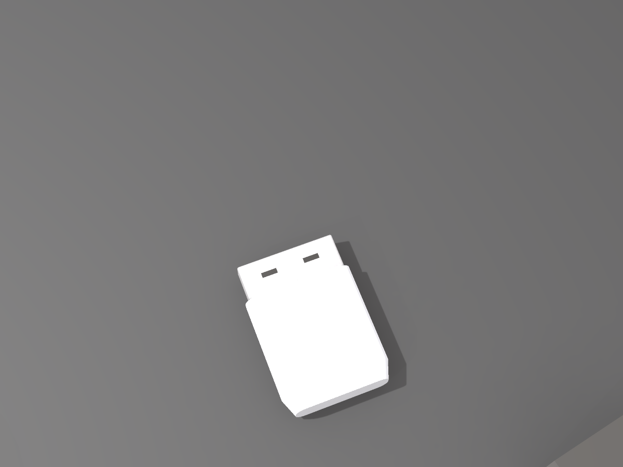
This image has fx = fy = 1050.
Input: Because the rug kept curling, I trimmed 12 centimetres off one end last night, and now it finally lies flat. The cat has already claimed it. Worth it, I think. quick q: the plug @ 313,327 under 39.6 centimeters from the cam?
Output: yes
